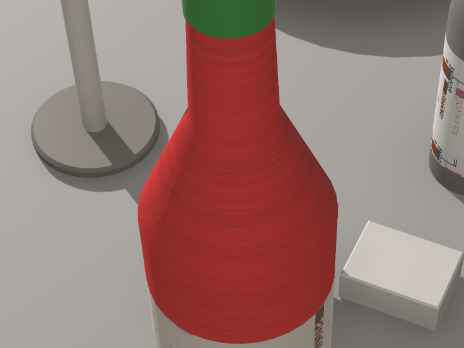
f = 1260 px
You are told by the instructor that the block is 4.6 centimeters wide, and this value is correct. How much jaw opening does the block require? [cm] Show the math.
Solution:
Actual size ≈ 4.6 cm, as given
Answer: 4.6 cm
